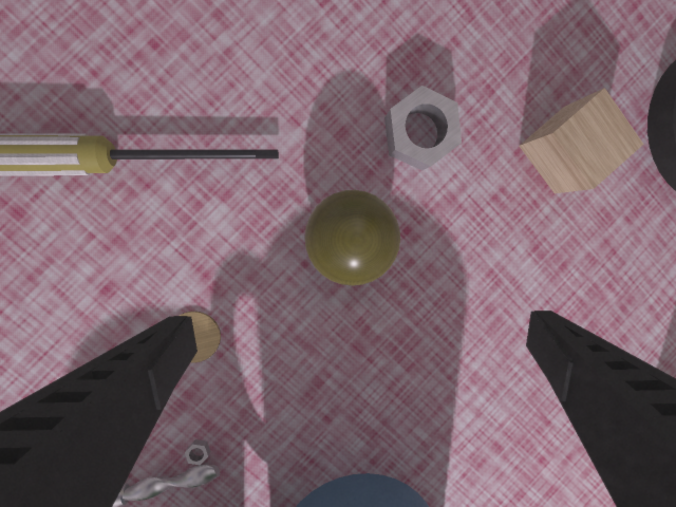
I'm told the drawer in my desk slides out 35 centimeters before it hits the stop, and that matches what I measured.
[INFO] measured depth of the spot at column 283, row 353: 21.6 centimeters.
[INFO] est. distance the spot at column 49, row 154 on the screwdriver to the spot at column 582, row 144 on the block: 22.9 centimeters.
